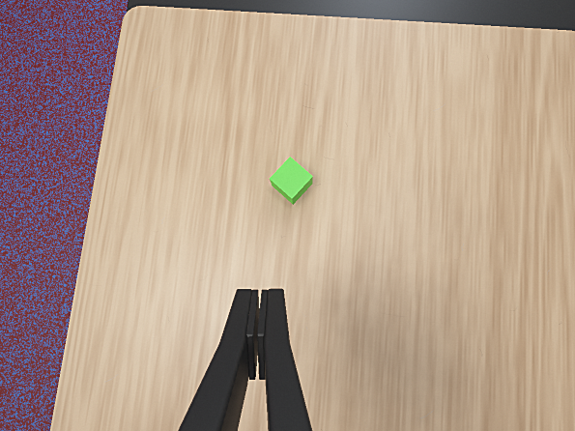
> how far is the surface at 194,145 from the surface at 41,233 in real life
Estimated: 940 mm.
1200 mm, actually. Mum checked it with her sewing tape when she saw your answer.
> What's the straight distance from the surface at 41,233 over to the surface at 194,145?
I get 1200 mm.
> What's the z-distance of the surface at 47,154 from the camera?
1414 mm from the camera.
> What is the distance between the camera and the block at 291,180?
That's 395 mm.
